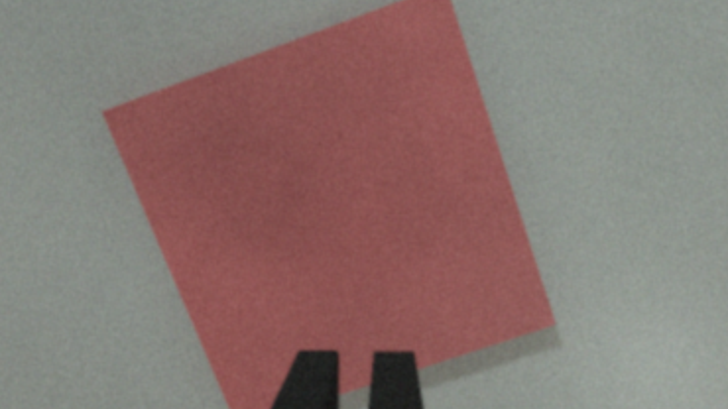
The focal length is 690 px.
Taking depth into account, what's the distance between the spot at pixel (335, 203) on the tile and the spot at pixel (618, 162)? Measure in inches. 3.5 in
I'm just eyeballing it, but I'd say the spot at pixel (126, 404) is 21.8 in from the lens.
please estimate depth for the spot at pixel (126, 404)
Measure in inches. 9.3 in
